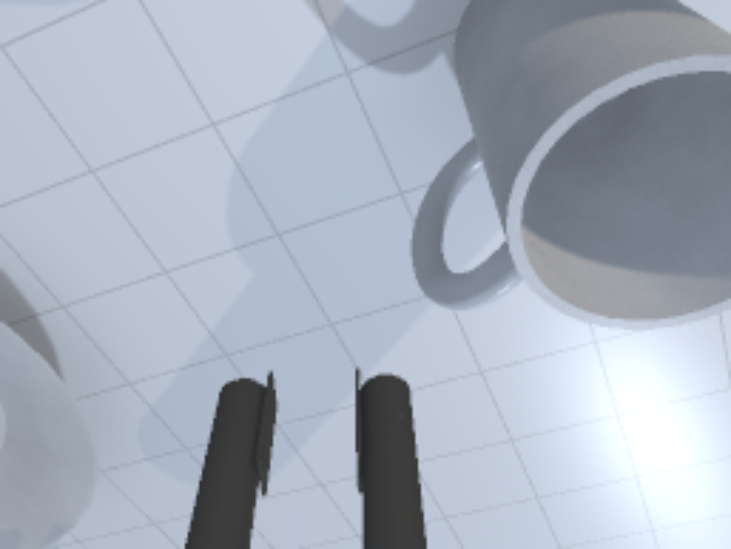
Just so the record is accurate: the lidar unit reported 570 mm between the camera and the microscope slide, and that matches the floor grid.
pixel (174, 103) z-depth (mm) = 216
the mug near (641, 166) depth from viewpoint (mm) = 182
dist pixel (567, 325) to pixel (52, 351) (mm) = 240
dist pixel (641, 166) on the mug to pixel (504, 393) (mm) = 159
